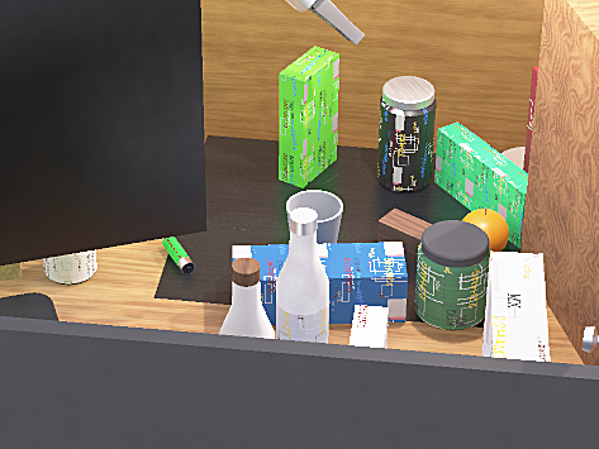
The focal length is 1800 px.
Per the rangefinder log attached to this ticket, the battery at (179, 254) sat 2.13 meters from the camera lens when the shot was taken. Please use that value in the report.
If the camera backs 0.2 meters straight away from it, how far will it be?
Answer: 2.33 meters
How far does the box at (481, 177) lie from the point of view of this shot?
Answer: 2.19 meters
